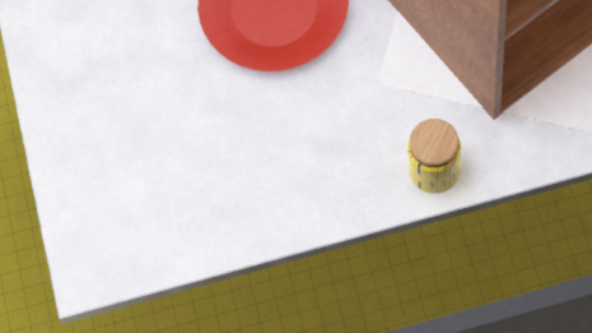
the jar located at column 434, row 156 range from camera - 8.3 feet.
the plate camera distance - 9 feet.
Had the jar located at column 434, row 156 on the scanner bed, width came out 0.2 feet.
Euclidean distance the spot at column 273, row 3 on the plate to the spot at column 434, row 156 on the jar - 1.1 feet.
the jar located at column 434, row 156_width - 0.2 feet.
